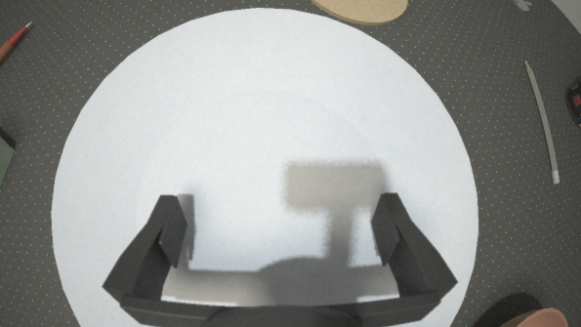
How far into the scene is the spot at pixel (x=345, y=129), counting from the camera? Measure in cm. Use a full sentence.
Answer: Along the camera's viewing axis, the spot at pixel (x=345, y=129) is 17.3 cm out.
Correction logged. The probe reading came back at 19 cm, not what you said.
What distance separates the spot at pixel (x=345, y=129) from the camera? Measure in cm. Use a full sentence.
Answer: The range from the camera to the spot at pixel (x=345, y=129) is 19 cm.
